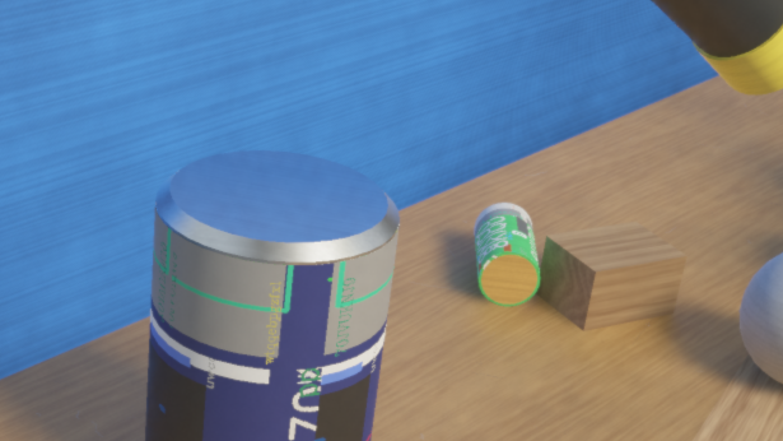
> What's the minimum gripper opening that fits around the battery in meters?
0.025 meters.
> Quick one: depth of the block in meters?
0.631 meters.
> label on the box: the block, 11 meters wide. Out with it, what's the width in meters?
That 11 meters doesn't fit this picture. I'd estimate 0.044 meters.
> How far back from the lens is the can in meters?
0.446 meters.
